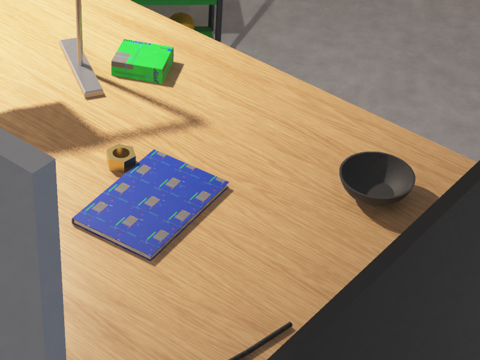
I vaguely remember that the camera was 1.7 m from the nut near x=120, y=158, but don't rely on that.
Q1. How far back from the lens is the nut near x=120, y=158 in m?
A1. 1.71 m.

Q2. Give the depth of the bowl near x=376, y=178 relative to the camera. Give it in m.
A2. 1.7 m.

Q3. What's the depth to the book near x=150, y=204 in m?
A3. 1.62 m.

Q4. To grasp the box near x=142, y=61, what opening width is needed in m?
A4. 0.09 m.

